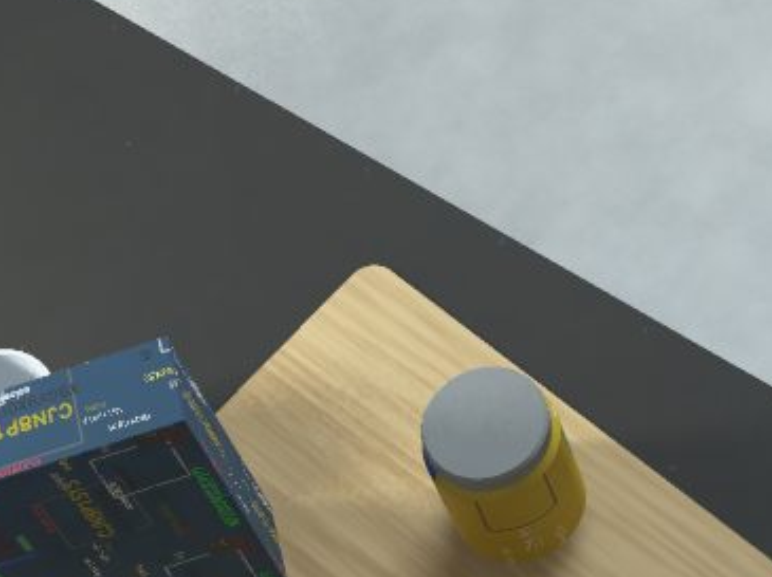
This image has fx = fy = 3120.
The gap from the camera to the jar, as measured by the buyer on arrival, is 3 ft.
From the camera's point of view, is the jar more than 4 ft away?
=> nope
